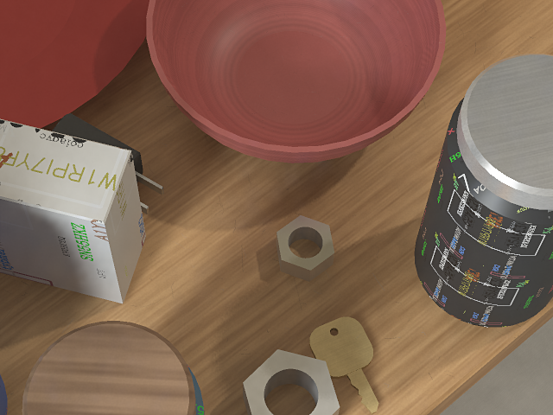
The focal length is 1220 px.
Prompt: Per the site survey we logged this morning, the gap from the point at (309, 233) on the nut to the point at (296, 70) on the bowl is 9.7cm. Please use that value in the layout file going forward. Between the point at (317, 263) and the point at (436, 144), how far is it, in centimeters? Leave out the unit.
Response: 9.8

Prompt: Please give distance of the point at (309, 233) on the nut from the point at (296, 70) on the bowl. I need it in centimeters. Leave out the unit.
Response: 9.7

